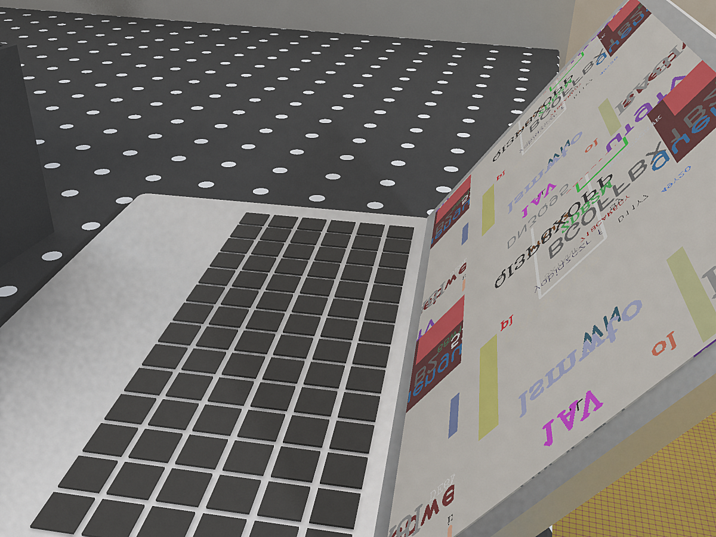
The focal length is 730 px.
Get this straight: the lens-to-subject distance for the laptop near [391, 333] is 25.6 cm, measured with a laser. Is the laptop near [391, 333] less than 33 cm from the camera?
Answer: Yes
